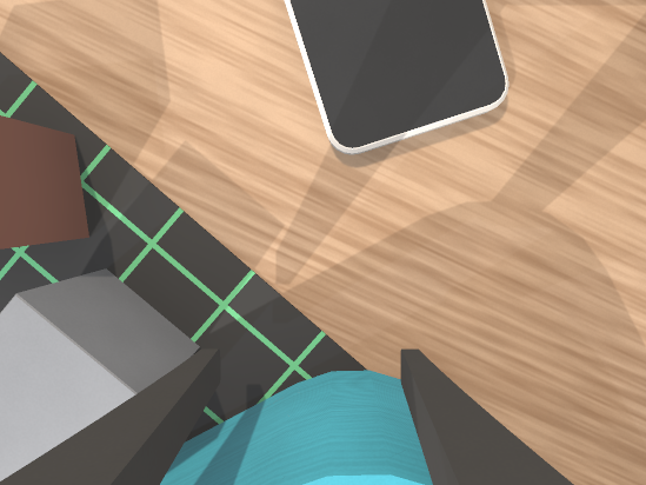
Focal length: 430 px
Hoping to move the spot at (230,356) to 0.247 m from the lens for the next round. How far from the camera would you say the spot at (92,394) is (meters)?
The depth is 0.137 m.
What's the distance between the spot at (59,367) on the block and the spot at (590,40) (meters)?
Estimated: 0.231 m.
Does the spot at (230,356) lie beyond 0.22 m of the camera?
no
